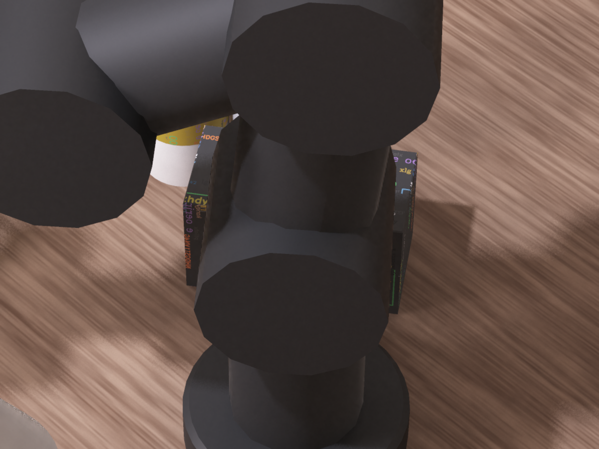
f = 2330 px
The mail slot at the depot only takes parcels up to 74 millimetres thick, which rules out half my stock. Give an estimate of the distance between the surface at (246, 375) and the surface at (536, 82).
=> 395 millimetres
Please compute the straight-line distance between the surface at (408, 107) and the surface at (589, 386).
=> 384 millimetres
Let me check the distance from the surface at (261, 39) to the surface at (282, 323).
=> 213 millimetres
